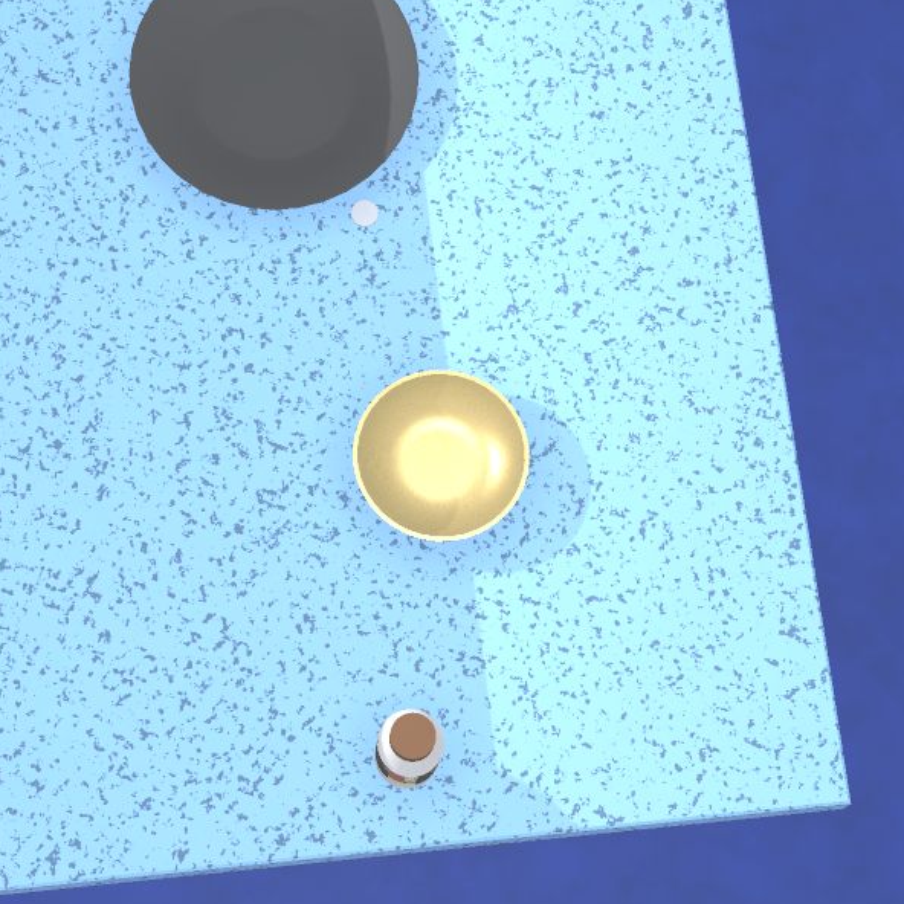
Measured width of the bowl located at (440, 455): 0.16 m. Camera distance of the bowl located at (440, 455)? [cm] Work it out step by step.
Physical span = 16.0 cm (given)
Endpoints: (353, 455), (527, 455)
Apparent span = 527 − 353 = 174 px
Focal length ≈ 3010 px
Distance from the camera = focal length × physical span / apparent span = 3010 × 16.0 / 174 = 276.8 cm
